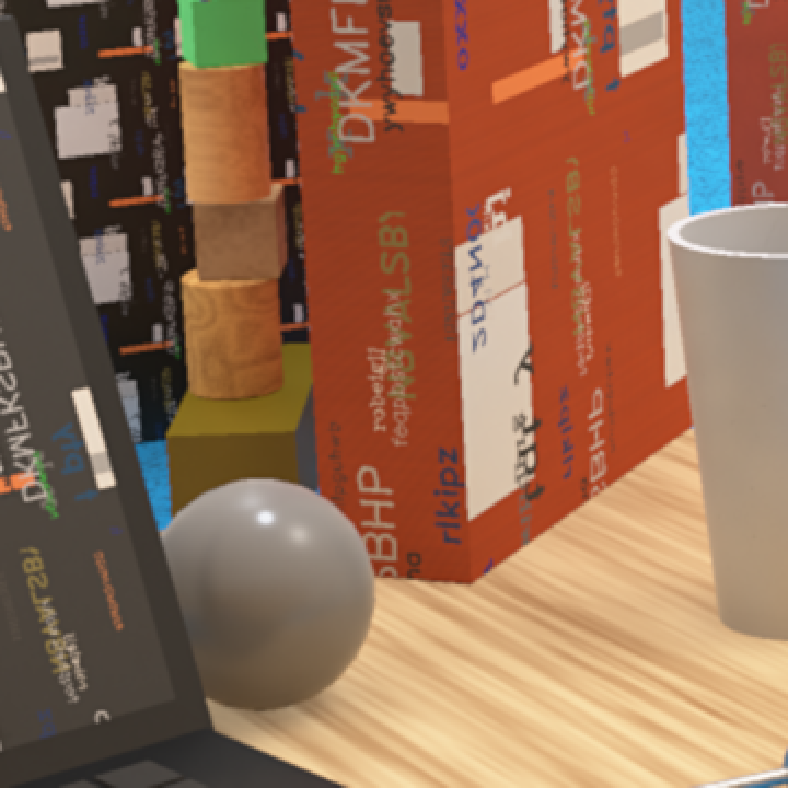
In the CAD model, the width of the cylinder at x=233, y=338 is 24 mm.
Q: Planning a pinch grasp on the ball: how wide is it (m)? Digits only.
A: 0.041
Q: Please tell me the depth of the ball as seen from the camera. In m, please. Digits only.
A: 0.766
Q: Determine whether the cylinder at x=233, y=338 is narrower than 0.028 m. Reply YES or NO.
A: YES
